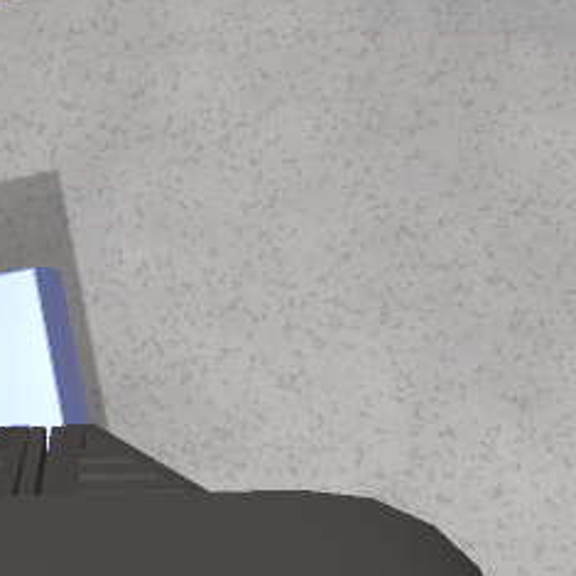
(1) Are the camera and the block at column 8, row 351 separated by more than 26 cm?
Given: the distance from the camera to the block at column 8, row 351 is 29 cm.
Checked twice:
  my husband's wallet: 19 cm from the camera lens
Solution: yes
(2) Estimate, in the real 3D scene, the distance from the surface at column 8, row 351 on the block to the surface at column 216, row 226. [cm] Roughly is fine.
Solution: 9 cm
